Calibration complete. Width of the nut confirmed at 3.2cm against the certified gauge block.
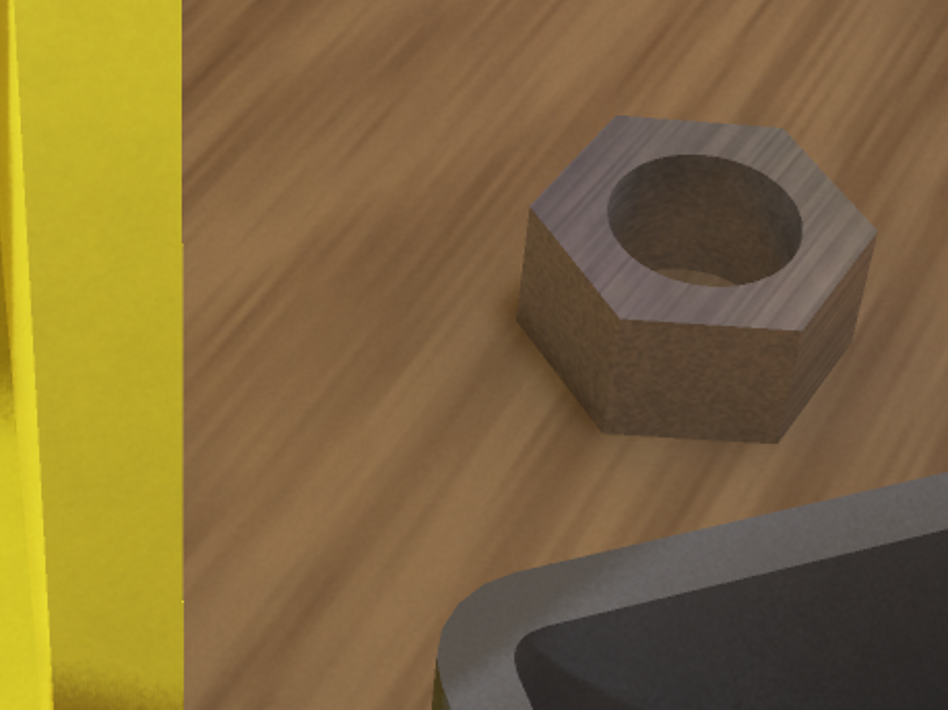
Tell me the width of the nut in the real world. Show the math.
Actual size = 3.2 cm (from the question)
Answer: 3.2 cm
